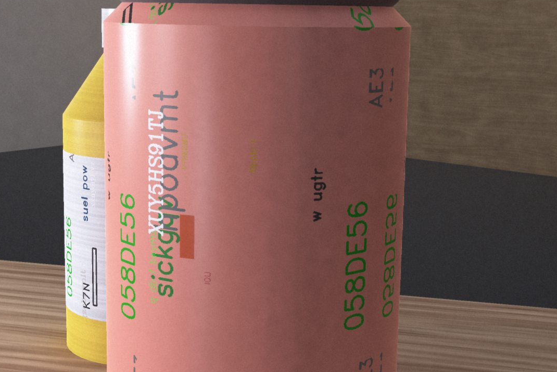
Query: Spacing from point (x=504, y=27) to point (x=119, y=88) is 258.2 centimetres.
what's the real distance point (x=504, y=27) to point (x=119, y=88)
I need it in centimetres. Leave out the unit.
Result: 258.2
